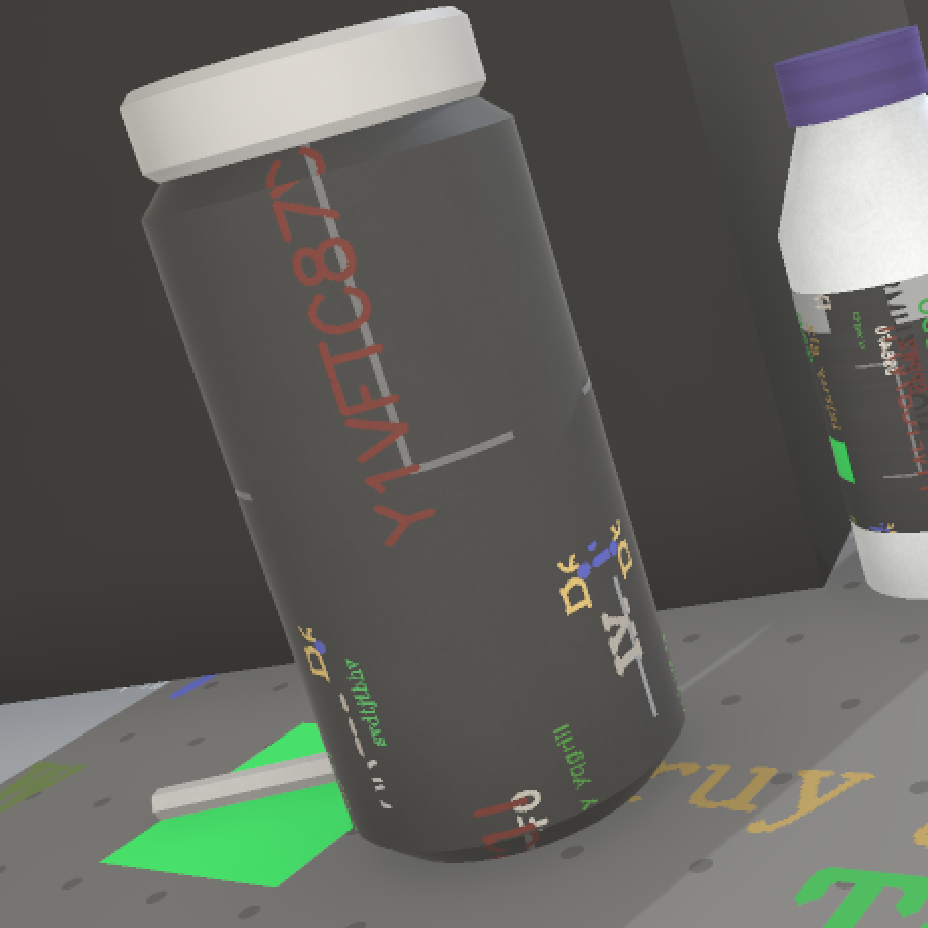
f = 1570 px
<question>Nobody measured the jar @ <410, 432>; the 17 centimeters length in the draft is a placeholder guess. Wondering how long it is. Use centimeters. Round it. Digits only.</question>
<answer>14</answer>
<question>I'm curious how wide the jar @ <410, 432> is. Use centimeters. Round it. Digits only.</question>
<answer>6</answer>
